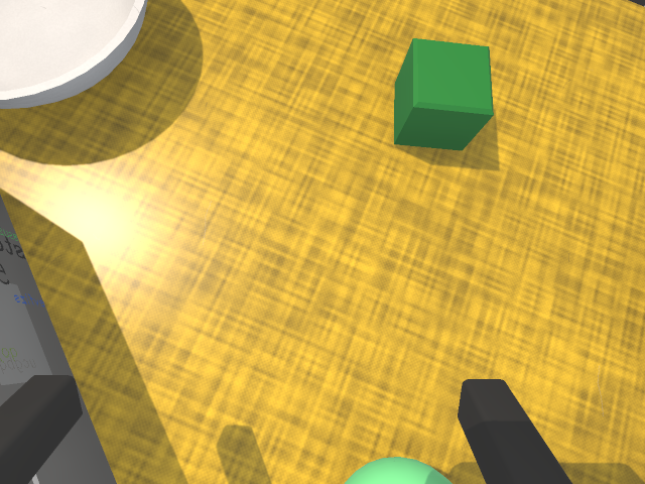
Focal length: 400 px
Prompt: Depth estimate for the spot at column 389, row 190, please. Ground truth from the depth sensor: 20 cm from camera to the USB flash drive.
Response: Roughly 15 cm.

